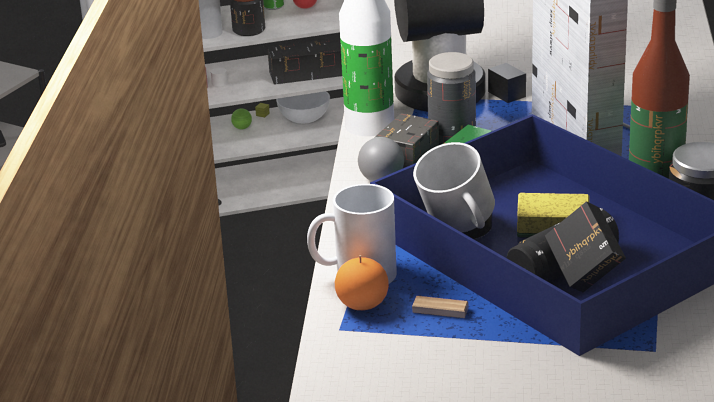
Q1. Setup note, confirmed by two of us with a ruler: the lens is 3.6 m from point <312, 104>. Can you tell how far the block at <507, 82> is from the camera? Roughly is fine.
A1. 2.1 m

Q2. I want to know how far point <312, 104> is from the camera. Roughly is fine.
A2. 3.6 m

